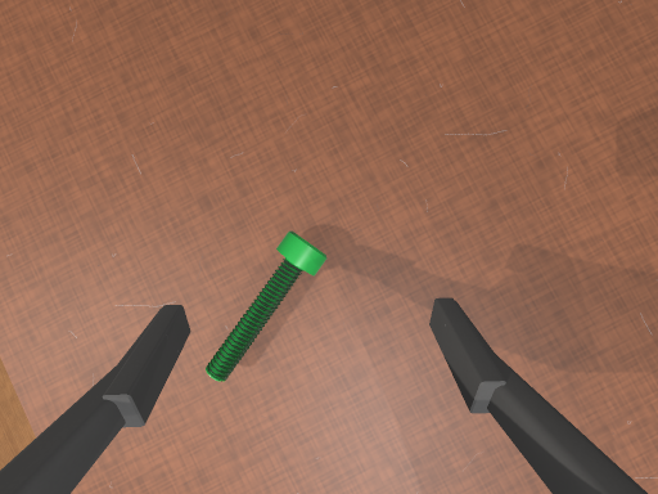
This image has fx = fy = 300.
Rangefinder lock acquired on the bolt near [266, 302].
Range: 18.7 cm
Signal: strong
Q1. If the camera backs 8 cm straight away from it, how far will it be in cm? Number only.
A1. 26.7

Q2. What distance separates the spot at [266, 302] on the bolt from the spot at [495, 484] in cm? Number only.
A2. 19.4

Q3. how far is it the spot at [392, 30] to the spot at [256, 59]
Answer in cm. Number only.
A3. 10.1

